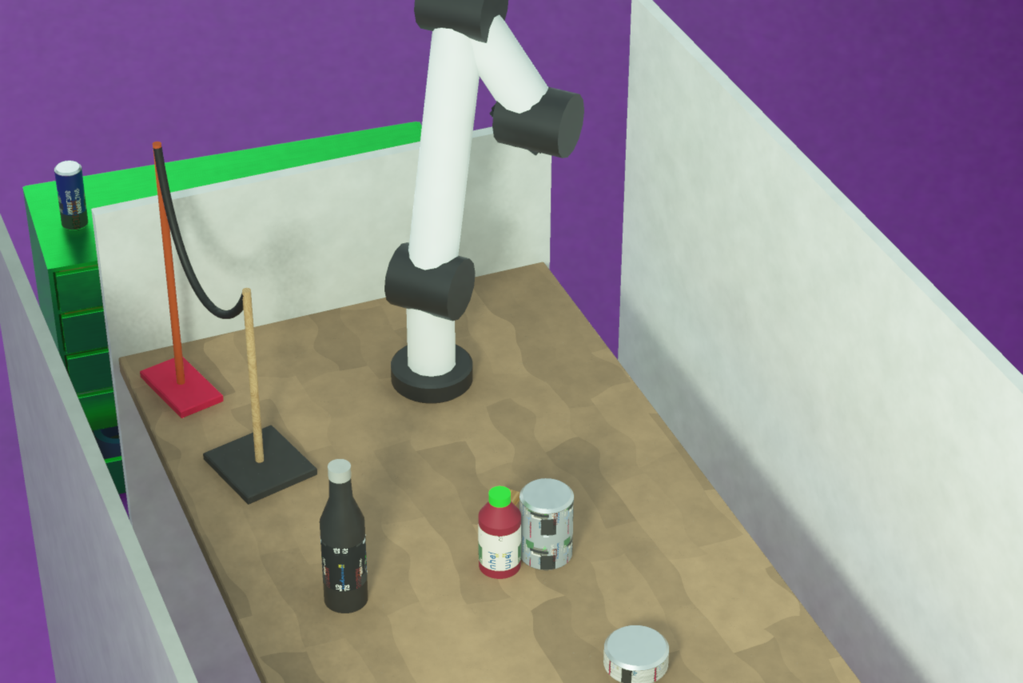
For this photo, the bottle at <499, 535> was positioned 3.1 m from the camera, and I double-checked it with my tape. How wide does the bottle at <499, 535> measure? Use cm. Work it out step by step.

Depth ≈ 310.0 cm (as stated)
Edges: (479, 532), (520, 532)
Apparent span = 520 − 479 = 41 px
Focal length ≈ 2280 px
Physical span = depth × apparent span / focal length = 310.0 × 41 / 2280 = 5.6 cm
